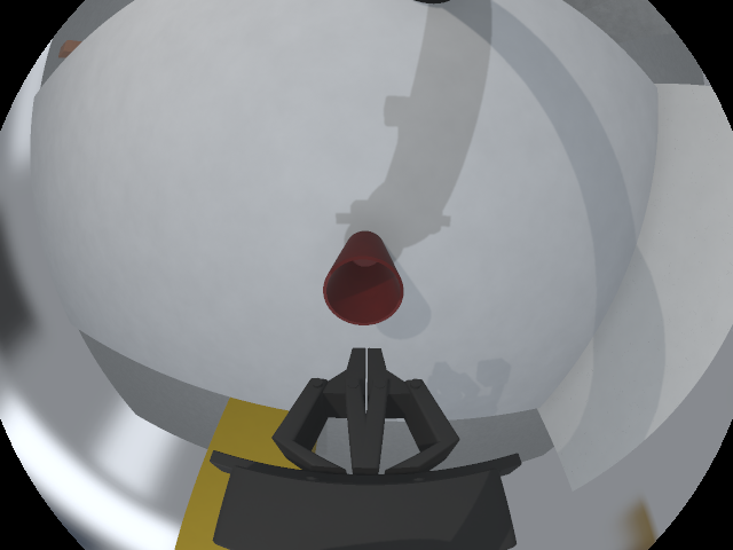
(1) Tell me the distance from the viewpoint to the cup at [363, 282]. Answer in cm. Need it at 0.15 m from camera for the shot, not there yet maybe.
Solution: roughly 28 cm
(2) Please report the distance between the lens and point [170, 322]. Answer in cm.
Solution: roughly 37.2 cm
